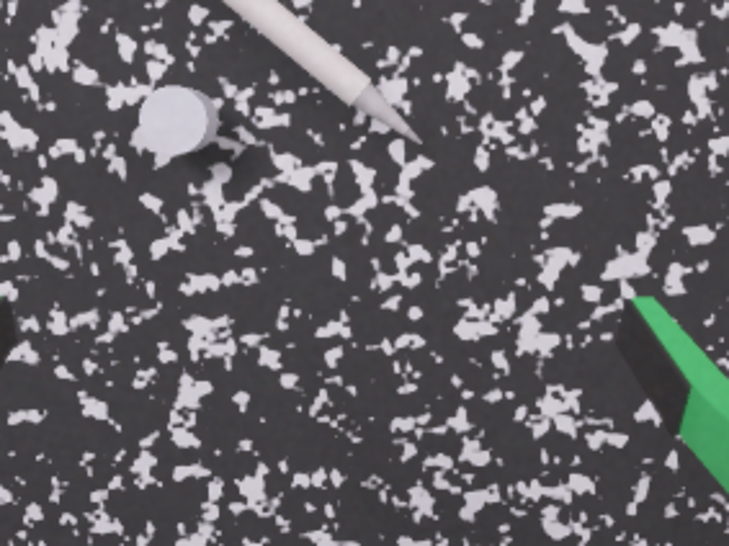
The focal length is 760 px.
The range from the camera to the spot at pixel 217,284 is 24.8 centimetres.
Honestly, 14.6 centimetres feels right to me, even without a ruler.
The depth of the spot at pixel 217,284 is 24.8 centimetres.
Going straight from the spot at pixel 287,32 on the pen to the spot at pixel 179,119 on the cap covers 4.2 centimetres.
